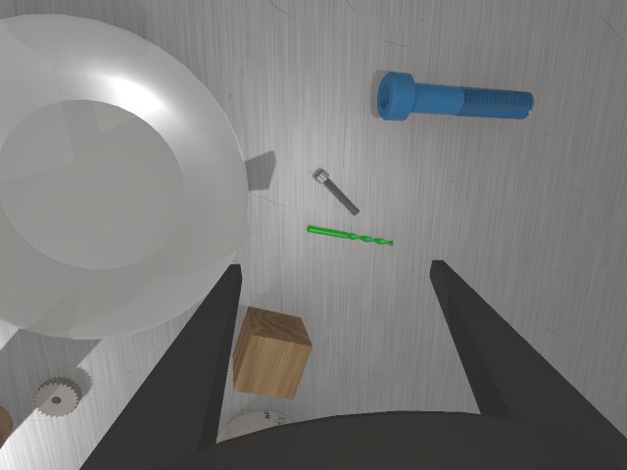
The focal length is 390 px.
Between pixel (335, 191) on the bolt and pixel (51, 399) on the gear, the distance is 24.8cm.
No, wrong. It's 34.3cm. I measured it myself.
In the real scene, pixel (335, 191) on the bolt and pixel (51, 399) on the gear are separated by 34.3cm, point to point.
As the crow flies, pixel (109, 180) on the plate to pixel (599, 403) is 70.4cm.
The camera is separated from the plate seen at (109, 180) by 34.2cm.
